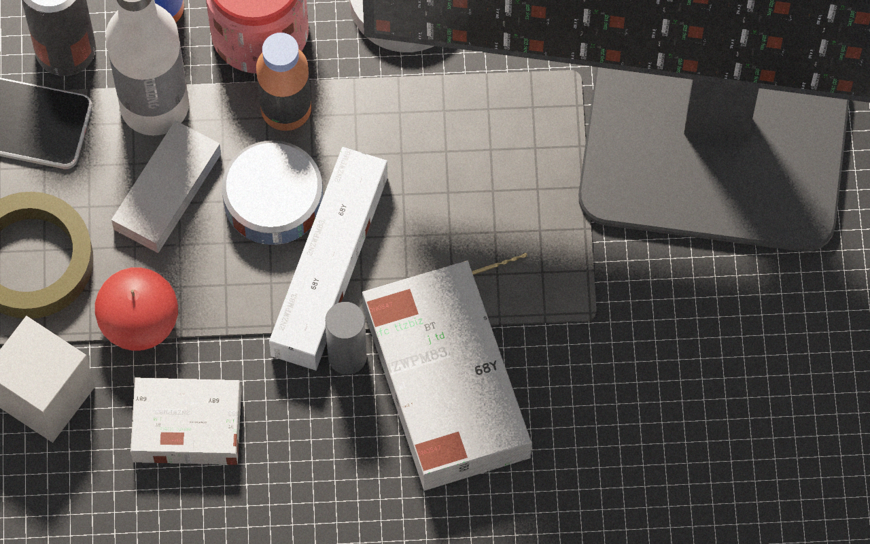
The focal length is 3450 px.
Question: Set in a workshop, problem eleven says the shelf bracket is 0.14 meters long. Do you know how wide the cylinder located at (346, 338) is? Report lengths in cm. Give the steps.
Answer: Depth ≈ 282.4 cm
Endpoints: (327, 339), (365, 336)
Size in pixels = √((365 - 327)² + (339 - 336)²) = 38 px
Real size = depth · size in pixels / focal length = 282.4 · 38 / 3450 = 3.1 cm
